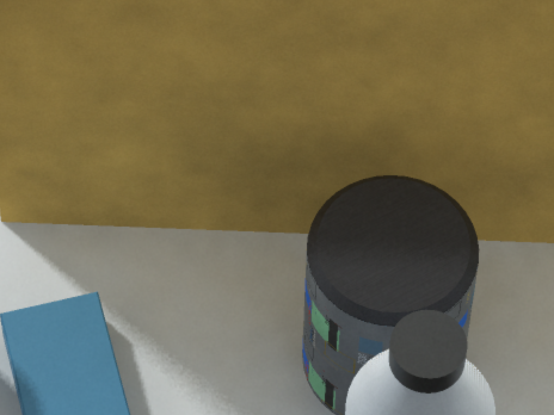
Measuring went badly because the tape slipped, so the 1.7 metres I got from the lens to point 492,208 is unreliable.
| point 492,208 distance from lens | 1.3 metres |
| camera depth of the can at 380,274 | 1.2 metres |
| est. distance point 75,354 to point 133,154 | 0.1 metres |
